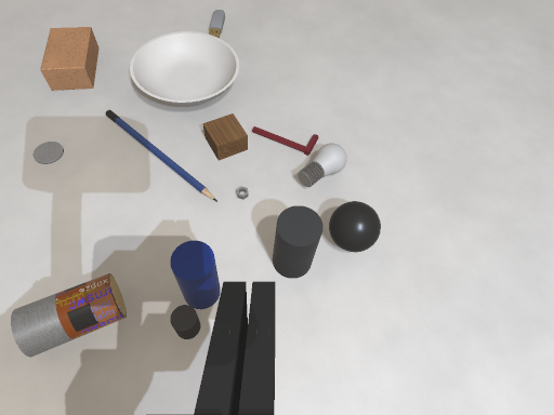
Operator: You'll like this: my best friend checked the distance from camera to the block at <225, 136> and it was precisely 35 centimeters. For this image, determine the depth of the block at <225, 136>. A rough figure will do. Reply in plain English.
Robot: The depth of the block at <225, 136> is 35 centimeters.
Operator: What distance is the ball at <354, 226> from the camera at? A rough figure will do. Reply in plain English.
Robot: The distance from the camera to the ball at <354, 226> is 29 centimeters.
